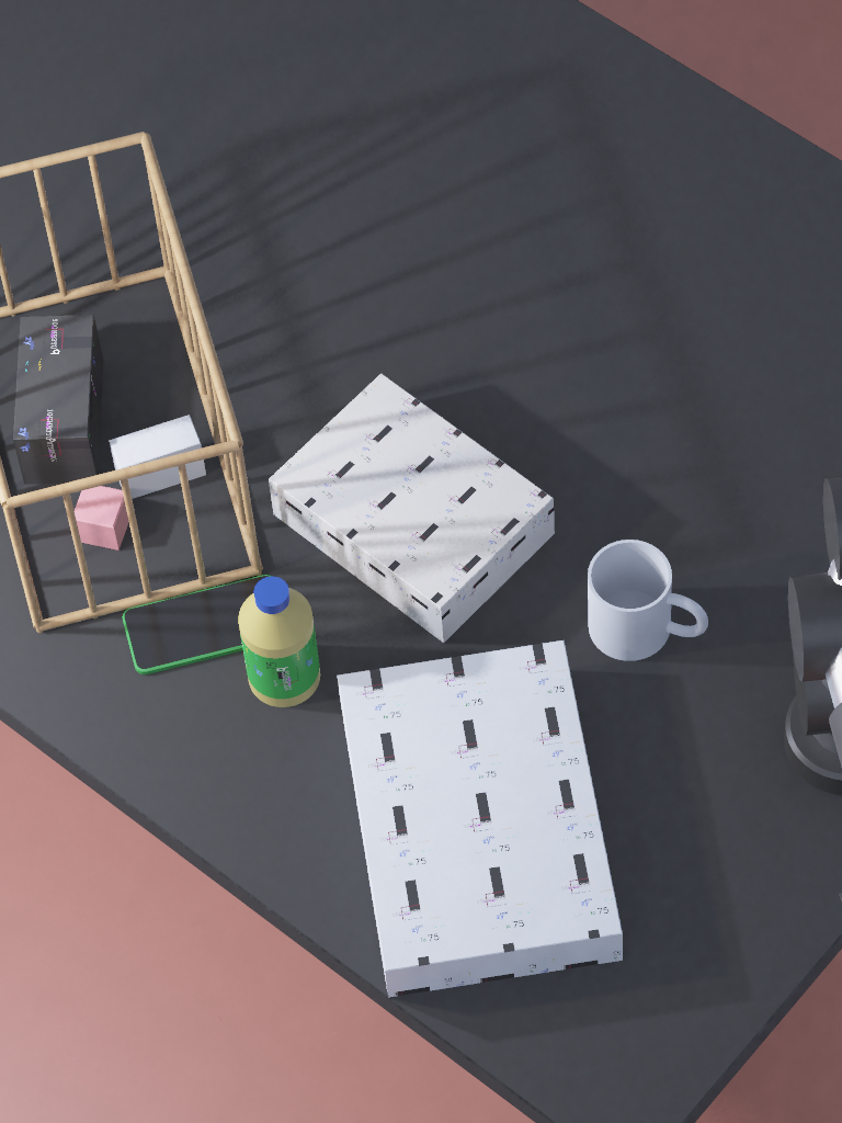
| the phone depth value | 332 cm |
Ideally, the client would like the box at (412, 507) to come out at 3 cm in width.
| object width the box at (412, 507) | 22 cm |
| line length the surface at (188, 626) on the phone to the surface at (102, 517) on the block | 13 cm |
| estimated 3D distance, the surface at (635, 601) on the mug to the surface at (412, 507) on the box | 22 cm |
